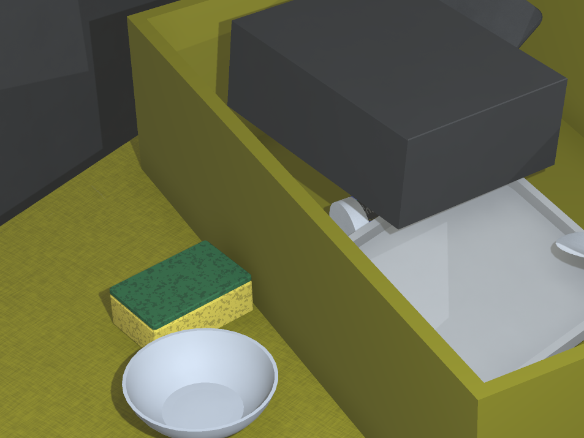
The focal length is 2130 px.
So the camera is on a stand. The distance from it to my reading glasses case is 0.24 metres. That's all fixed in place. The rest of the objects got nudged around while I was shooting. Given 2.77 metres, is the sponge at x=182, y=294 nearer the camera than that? yes
